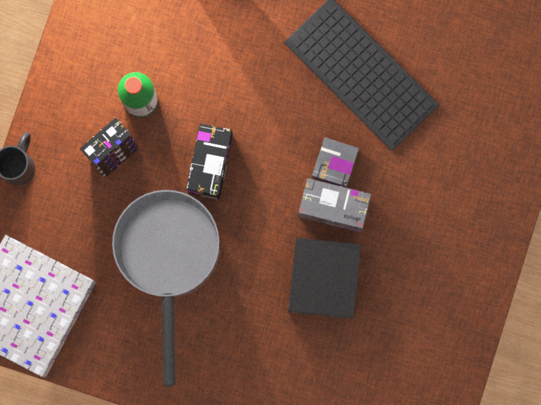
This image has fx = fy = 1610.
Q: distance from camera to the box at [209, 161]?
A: 3.07 m or so.
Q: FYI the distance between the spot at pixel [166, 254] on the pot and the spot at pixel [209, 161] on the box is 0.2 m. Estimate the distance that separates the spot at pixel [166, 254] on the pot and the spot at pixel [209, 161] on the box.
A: It comes to 0.2 m.
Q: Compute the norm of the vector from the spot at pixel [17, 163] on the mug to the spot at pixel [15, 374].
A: It comes to 0.82 m.
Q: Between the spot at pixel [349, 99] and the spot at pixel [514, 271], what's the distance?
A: It comes to 0.45 m.
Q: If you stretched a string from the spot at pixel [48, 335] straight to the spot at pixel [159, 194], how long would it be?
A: I get 0.34 m.
